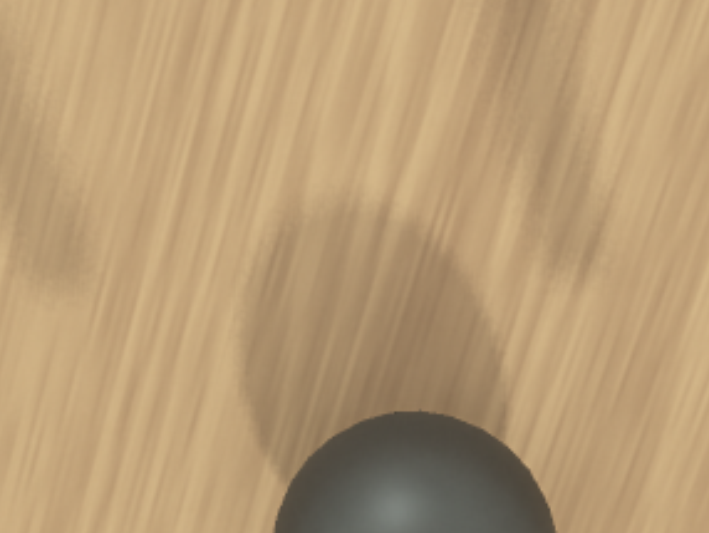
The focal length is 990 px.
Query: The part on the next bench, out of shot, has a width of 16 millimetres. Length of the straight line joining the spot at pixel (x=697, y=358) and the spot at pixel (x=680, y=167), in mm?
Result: 30 millimetres
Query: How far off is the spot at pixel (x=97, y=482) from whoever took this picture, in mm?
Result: 158 millimetres
